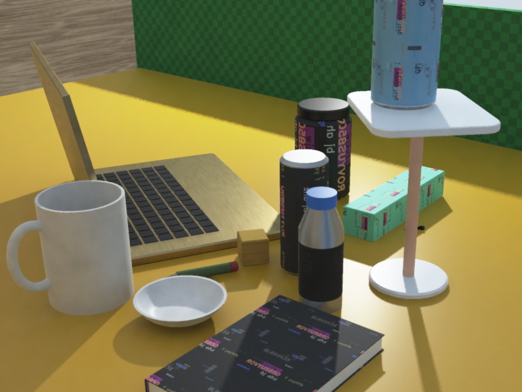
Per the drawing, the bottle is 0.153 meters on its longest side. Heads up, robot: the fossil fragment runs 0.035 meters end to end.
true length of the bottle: 0.153 meters
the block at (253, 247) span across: 0.044 meters
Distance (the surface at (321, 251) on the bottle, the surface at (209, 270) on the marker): 0.192 meters
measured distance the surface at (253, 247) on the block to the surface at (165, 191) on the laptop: 0.295 meters
